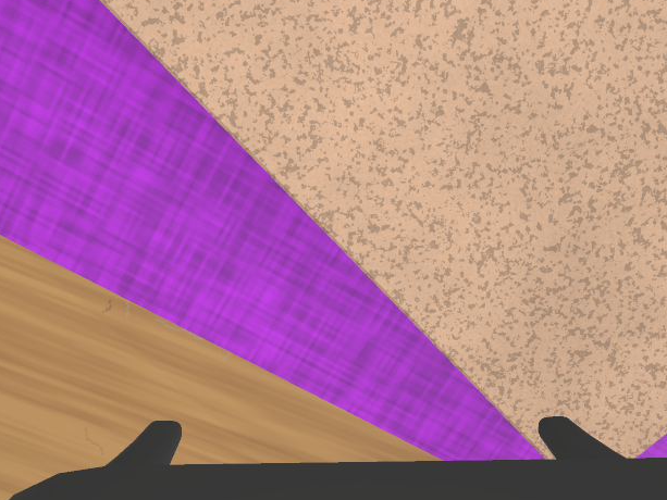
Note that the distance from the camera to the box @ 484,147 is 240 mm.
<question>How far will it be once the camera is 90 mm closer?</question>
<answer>That comes to 150 mm.</answer>
